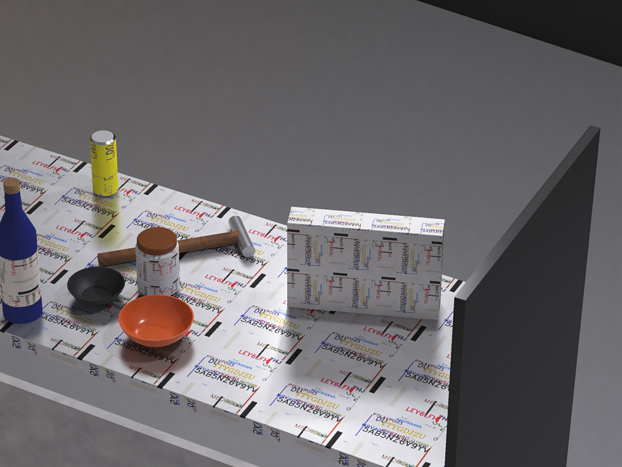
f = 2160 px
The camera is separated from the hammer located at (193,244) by 4.3 m.
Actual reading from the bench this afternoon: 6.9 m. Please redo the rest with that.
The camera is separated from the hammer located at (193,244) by 6.9 m.
